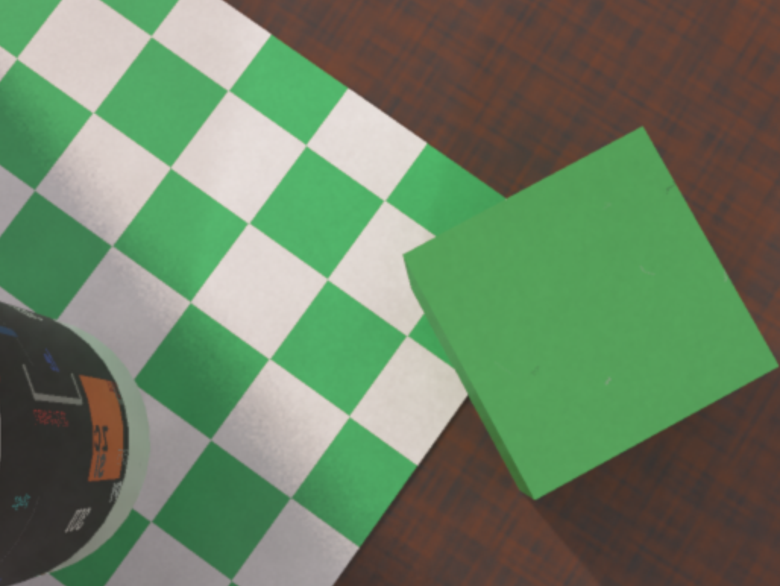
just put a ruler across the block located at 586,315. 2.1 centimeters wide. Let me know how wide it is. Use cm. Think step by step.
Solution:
Real size = 2.1 cm (given)
There's nothing to calculate: the width is 2.1 cm.
